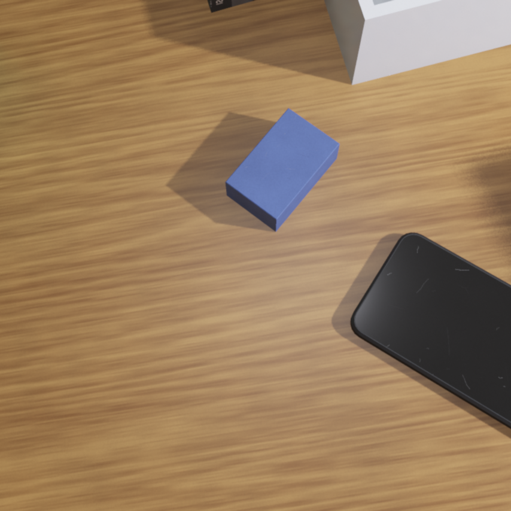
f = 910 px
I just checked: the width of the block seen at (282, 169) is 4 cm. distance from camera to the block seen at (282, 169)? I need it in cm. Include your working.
Actual size = 4.0 cm, as given
Edges: (255, 146), (309, 191)
Size in the image = √((309 - 255)² + (191 - 146)²) = 70 px
Distance from the camera = focal length × actual size / size in the image = 910 × 4.0 / 70 = 52.0 cm
